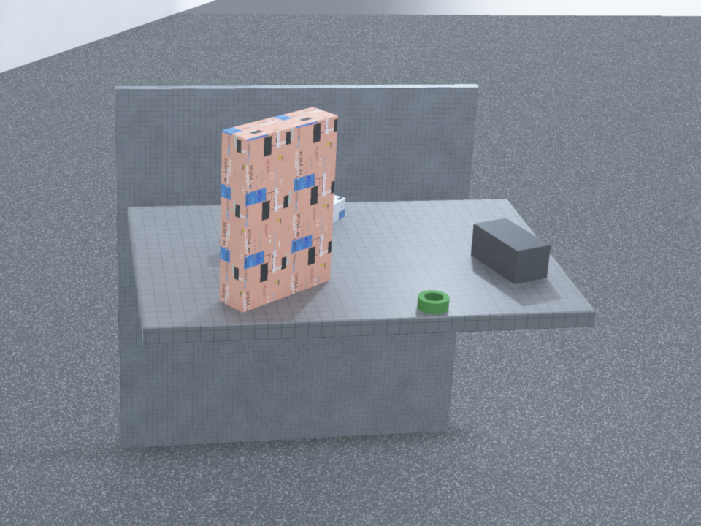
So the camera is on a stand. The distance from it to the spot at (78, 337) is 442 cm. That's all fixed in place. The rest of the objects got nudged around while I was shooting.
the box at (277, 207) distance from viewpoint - 270 cm
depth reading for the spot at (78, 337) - 442 cm
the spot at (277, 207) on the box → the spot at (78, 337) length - 189 cm
